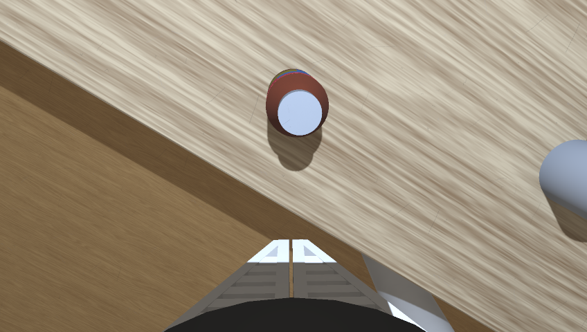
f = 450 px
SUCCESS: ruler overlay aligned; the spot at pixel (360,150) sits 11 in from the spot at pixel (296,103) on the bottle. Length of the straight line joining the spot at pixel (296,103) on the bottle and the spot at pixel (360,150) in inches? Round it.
11 in

